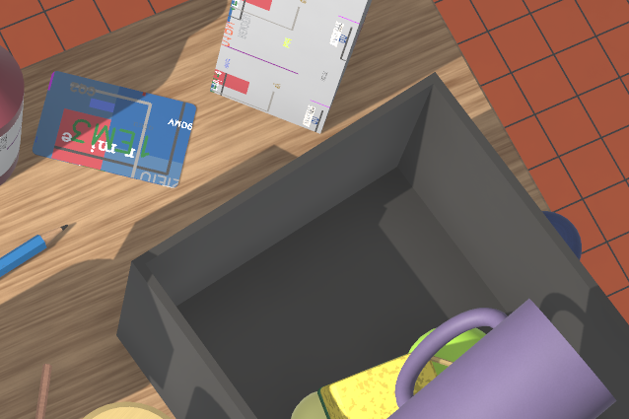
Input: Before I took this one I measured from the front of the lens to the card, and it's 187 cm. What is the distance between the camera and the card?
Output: 187 cm
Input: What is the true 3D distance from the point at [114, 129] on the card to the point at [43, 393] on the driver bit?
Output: 21 cm
